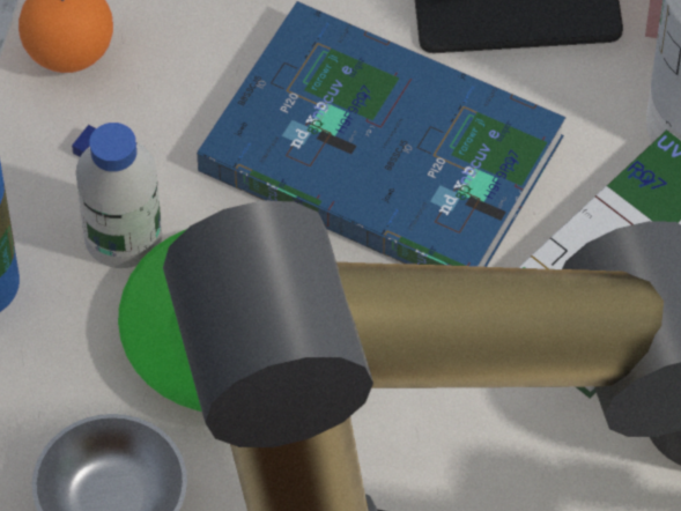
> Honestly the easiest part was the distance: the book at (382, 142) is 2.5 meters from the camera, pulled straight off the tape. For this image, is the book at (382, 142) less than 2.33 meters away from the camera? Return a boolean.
False
